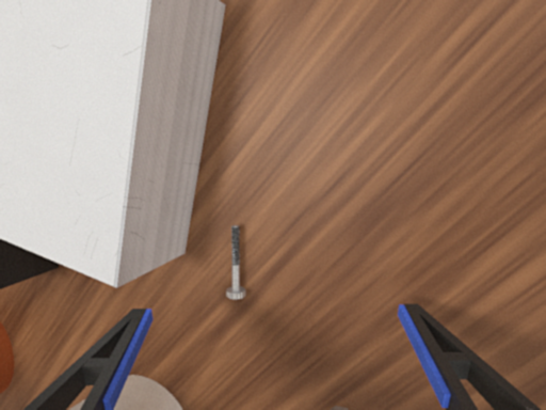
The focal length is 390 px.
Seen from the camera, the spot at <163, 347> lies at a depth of 16.9 cm.
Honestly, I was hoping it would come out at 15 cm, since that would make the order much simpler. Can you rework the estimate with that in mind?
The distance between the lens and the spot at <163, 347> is 16.9 cm.
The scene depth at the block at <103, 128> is 11.2 cm.
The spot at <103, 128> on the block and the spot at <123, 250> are 3.6 cm apart.
